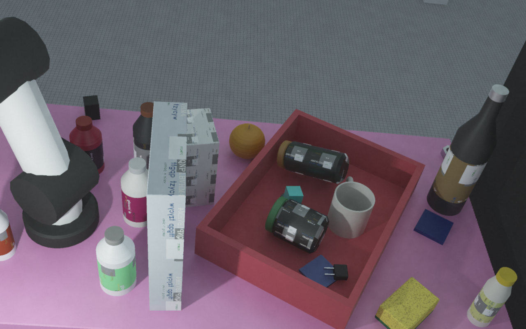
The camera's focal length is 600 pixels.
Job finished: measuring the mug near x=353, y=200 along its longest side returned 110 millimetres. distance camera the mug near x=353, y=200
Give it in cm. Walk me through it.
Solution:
Actual size ≈ 11.0 cm, as given
Edges: (340, 236), (359, 183)
Size in pixels = √((359 - 340)² + (236 - 183)²) = 56 px
Distance = focal length · actual size / size in pixels = 600 · 11.0 / 56 = 117.9 cm
